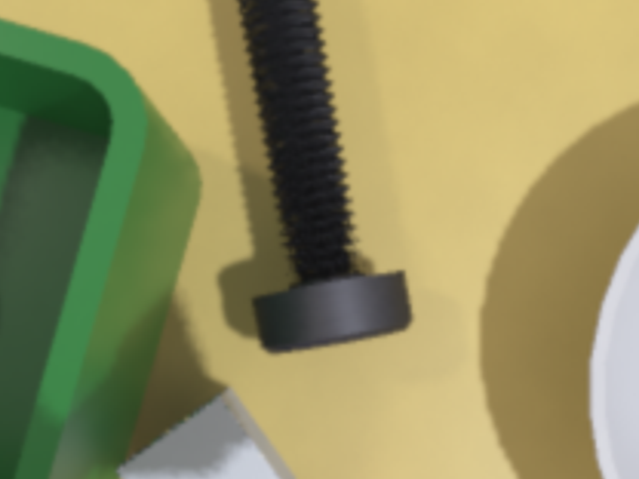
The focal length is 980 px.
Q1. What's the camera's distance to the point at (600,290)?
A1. 259 millimeters

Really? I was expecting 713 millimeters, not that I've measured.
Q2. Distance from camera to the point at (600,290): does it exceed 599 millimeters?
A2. no

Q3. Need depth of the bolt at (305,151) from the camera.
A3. 232 millimeters

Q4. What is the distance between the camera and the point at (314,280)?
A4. 230 millimeters

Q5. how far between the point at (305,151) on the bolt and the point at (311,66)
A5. 21 millimeters

